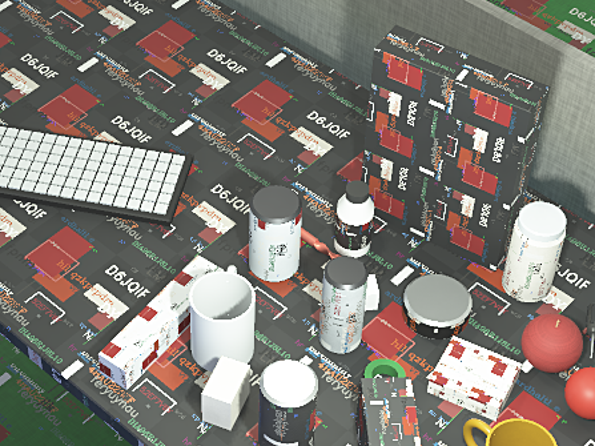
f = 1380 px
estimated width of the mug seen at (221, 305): 0.07 meters
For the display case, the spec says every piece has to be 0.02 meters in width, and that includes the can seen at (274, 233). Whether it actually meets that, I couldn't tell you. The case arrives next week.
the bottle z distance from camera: 1.78 meters
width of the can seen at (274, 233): 0.06 meters
